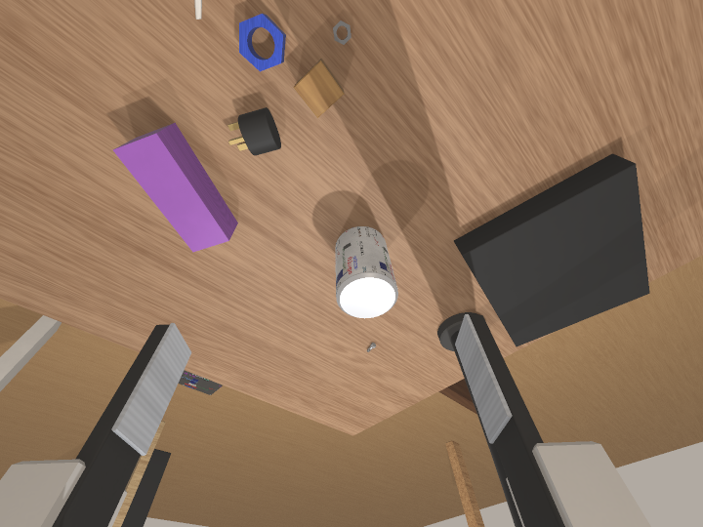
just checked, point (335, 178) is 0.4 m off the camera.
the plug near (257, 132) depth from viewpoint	0.33 m
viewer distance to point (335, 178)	0.4 m
